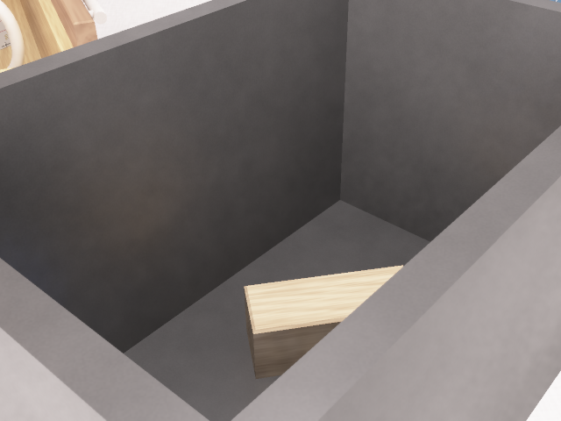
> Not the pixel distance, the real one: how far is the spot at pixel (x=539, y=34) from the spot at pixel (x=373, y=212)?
Roughly 17.6 centimeters
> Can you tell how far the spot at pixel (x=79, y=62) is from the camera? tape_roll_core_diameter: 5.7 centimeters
Roughly 28.2 centimeters
